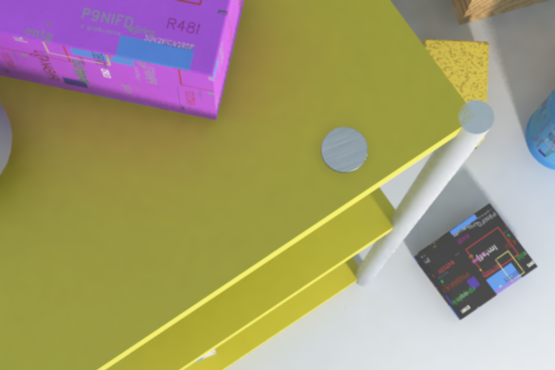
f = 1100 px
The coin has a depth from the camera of 0.547 metres.
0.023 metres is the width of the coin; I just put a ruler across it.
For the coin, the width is 0.023 metres.
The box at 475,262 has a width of 0.087 metres.
